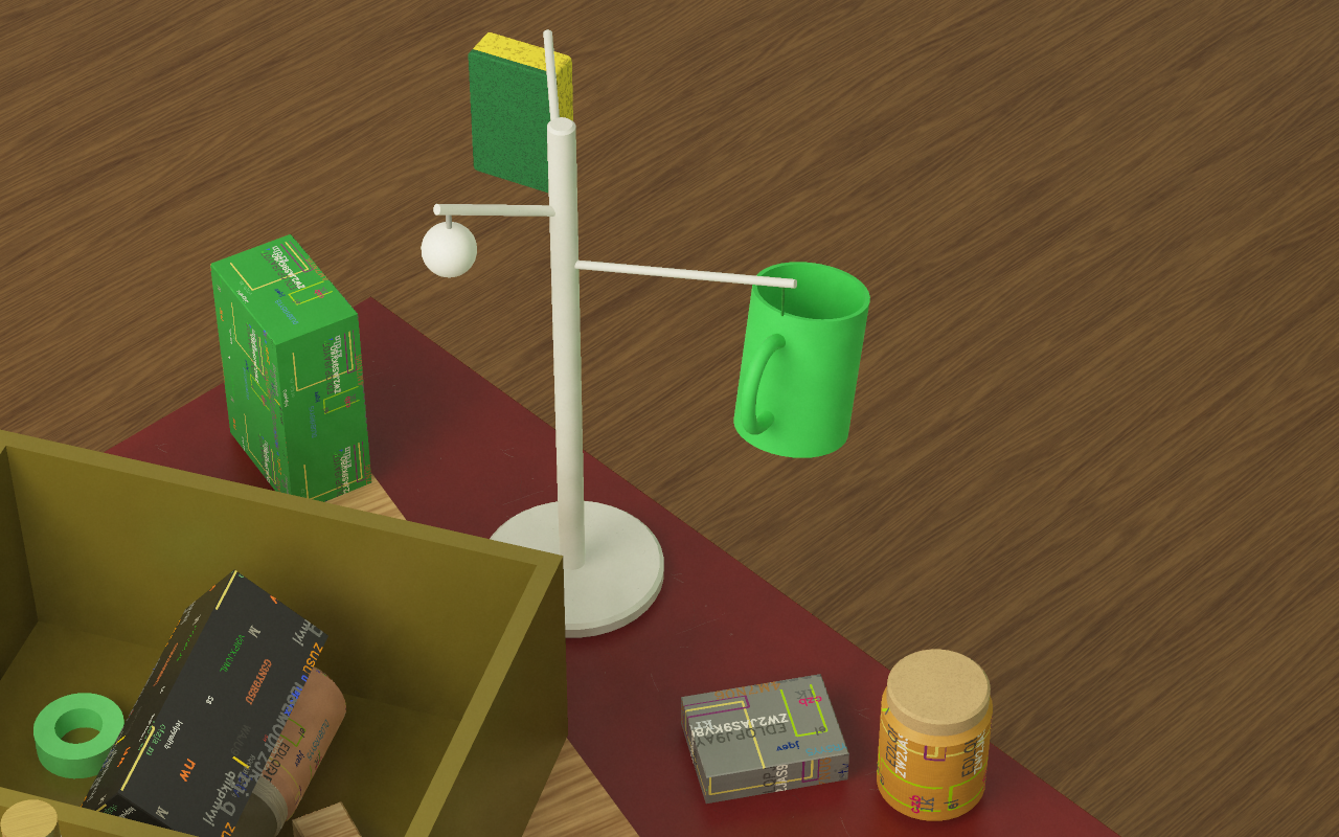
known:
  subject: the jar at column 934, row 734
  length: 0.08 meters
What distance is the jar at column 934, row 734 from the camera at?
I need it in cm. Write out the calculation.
Real span = 8.0 cm (given)
Opposite edges: (925, 819), (942, 649)
Span in pixels = √((942 - 925)² + (819 - 649)²) = 171 px
Focal length ≈ 3240 px
Depth = focal length × real span / span in pixels = 3240 × 8.0 / 171 = 151.6 cm
